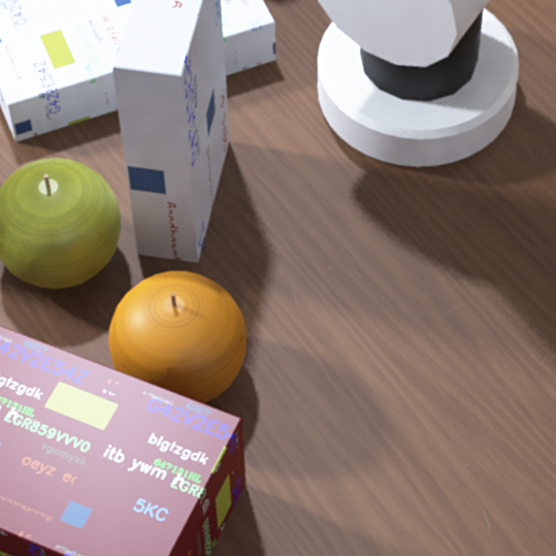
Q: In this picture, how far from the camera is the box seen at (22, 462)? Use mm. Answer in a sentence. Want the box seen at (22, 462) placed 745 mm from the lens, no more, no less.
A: Along the camera's viewing axis, the box seen at (22, 462) is 912 mm out.
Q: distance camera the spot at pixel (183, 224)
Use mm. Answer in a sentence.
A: The depth at the spot at pixel (183, 224) is 1038 mm.
